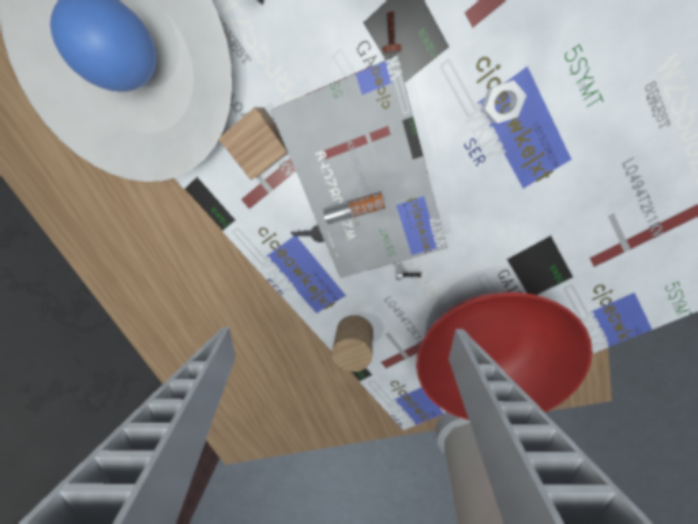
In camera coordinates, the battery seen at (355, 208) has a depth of 25.5 cm.
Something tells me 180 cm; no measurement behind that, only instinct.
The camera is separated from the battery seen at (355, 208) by 25.5 cm.
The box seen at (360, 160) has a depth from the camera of 25.3 cm.
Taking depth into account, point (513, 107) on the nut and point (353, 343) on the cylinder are 24.4 cm apart.
